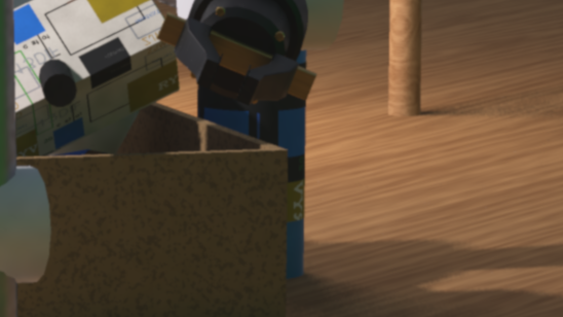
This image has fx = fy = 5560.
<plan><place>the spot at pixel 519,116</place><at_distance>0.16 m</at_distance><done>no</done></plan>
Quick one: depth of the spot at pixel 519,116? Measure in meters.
4.85
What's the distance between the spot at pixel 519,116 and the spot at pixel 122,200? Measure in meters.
1.28
